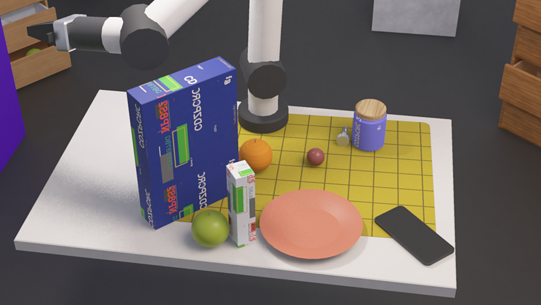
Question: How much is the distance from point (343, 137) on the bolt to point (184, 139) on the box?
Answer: I'd say 1.4 feet.

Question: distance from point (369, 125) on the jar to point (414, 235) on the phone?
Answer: Looks like 1 foot.

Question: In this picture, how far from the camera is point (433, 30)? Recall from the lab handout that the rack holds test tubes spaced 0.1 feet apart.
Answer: It's roughly 12.1 feet from the lens.

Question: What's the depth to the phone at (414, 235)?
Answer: I'd estimate 5.4 feet.

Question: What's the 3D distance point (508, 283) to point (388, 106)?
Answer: Roughly 3.2 feet.

